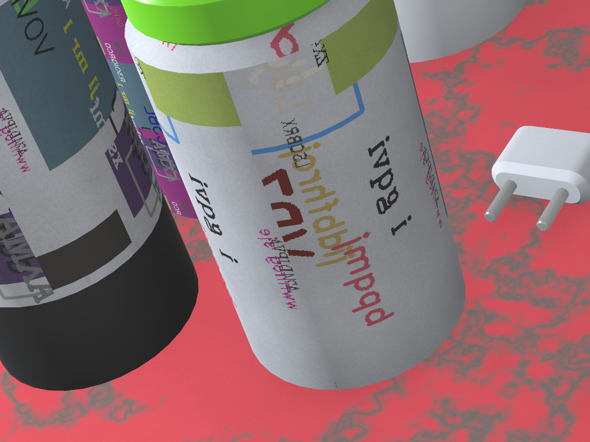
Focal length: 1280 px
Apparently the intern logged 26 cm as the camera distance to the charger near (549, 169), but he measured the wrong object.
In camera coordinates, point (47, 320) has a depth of 41.2 cm.
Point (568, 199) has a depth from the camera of 43.3 cm.
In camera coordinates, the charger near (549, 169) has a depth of 43.1 cm.
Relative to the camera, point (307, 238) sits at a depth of 35.3 cm.
